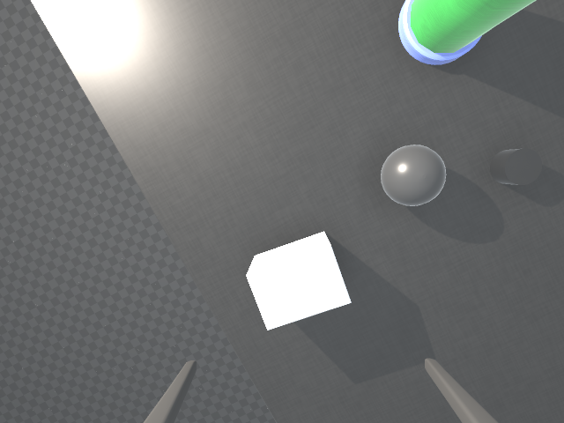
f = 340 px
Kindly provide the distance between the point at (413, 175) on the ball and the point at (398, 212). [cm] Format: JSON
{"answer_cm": 8.1}
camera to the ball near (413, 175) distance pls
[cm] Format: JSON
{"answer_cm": 33.6}
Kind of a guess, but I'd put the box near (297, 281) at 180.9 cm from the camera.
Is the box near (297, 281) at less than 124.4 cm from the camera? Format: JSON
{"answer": true}
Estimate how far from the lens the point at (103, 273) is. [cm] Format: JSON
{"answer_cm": 127.6}
